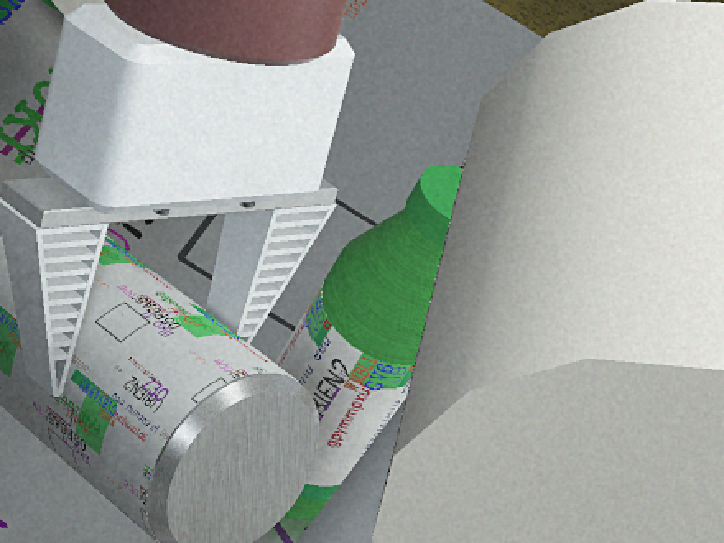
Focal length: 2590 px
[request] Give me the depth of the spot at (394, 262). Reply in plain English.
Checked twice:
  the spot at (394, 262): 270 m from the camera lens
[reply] About 0.96 m, going by the photo. Is 270 m a typo?
